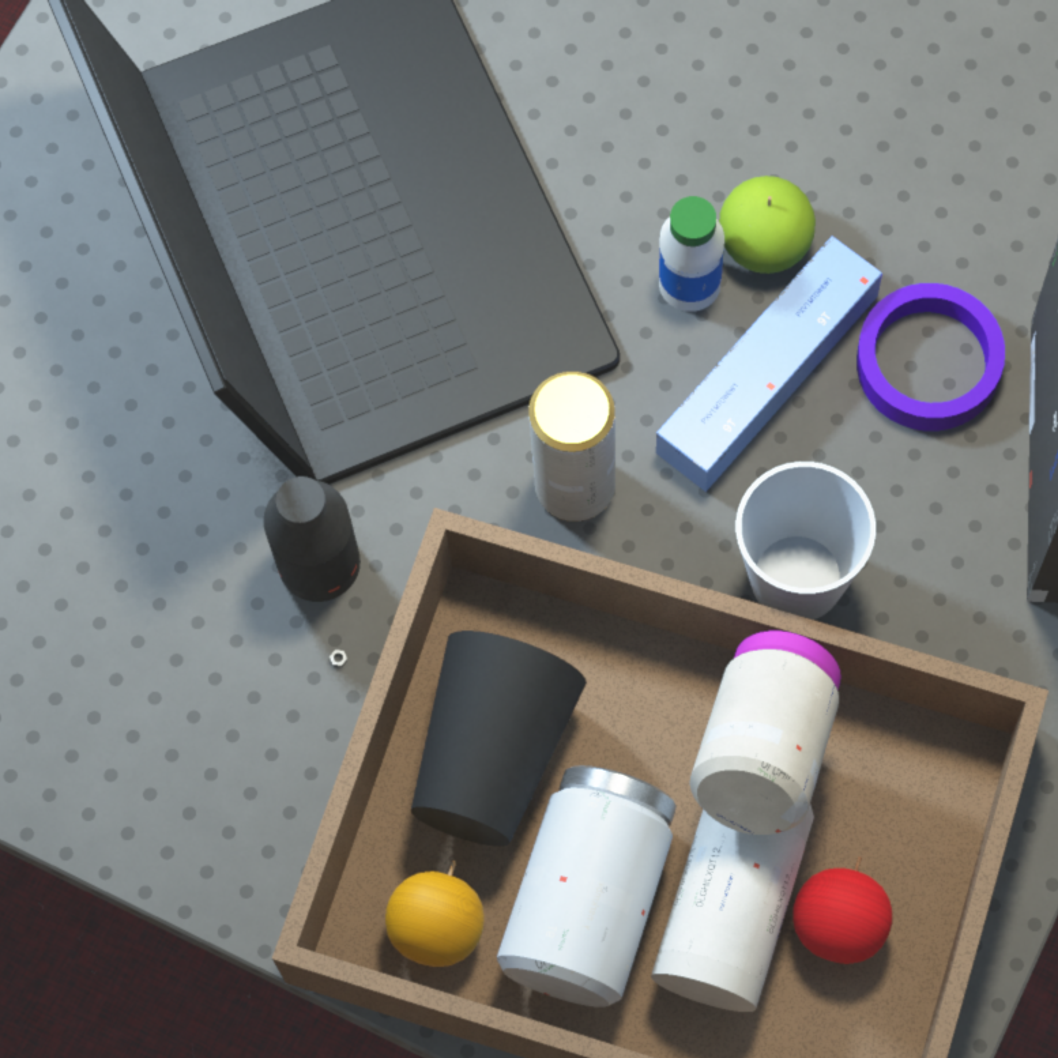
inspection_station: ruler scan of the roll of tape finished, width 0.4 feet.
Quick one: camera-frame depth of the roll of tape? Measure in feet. The depth is 8.3 feet.
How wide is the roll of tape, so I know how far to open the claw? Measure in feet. 0.4 feet
